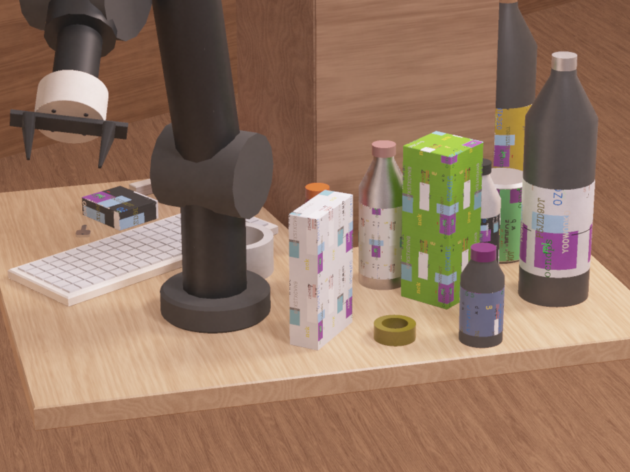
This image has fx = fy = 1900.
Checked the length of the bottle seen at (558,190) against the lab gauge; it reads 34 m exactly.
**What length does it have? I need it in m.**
About 0.32 m, going by the photo. Is 34 m a typo?

